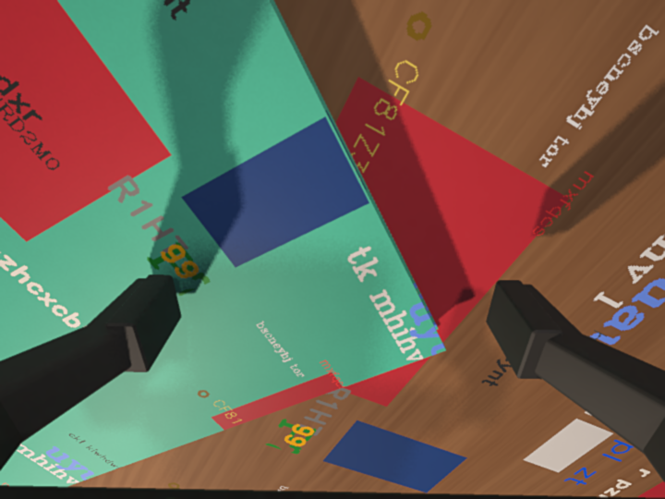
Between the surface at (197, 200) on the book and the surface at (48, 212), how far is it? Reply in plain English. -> My estimate is 1.5 in.
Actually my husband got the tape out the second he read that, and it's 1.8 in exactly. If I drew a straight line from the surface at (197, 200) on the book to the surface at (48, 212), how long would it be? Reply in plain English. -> The answer is 1.8 in.
